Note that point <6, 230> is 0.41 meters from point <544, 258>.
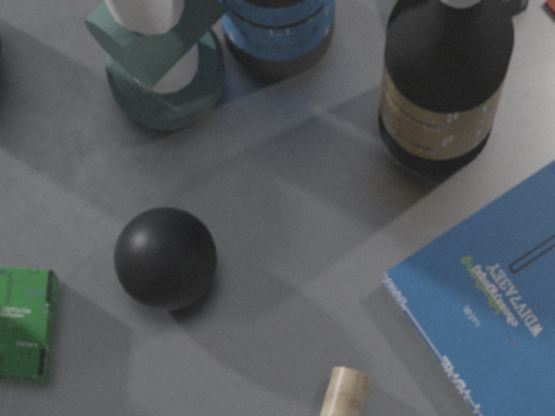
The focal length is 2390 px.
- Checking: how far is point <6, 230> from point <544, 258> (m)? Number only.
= 0.41
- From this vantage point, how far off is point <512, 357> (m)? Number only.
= 1.77
